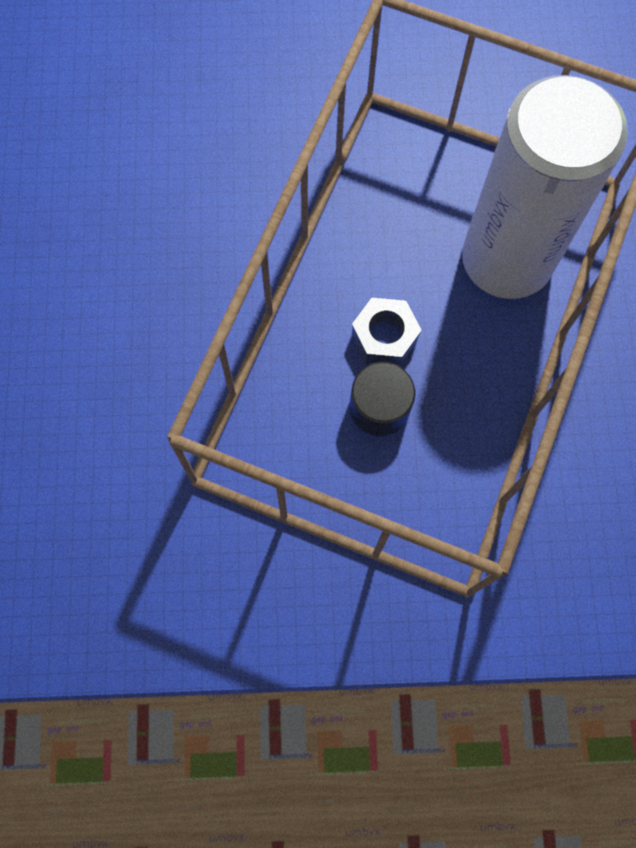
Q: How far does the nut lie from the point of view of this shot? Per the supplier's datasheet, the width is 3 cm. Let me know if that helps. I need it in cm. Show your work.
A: Physical size ≈ 3.0 cm (from the question)
Opposite edges: (352, 329), (418, 335)
Size in pixels = √((418 - 352)² + (335 - 329)²) = 66 px
Focal length ≈ 930 px
Depth = focal length · physical size / size in pixels = 930 · 3.0 / 66 = 42.3 cm
